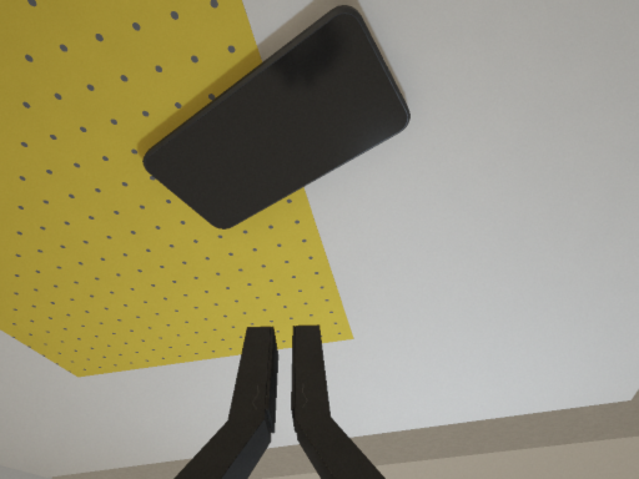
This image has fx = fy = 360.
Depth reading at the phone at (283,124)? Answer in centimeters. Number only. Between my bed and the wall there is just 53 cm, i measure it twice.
19.2
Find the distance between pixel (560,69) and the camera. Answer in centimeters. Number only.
18.4
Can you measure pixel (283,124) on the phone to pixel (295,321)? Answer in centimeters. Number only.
20.3
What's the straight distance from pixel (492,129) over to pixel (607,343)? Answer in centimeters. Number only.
32.4
